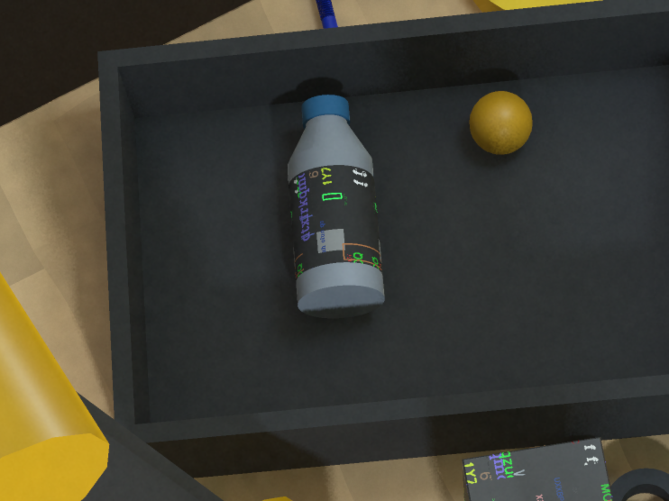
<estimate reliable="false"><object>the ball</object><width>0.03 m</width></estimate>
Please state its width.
0.04 m
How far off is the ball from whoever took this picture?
1.44 m
